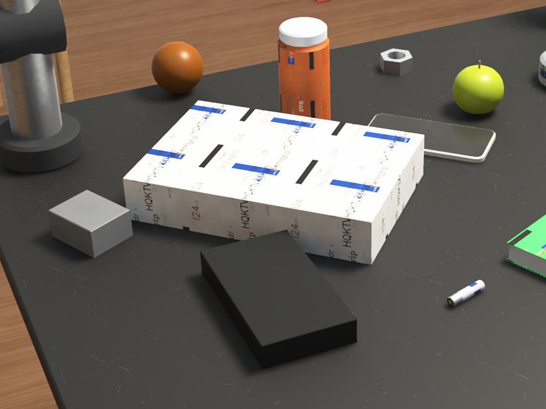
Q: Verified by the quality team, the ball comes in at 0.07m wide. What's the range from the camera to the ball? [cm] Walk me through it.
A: Real size ≈ 7.0 cm (your figure)
Edge pixels: (158, 48), (195, 85)
Size in pixels = √((195 - 158)² + (85 - 48)²) = 52 px
Focal length ≈ 1240 px
Distance from the camera = focal length × real size / size in pixels = 1240 × 7.0 / 52 = 166.9 cm
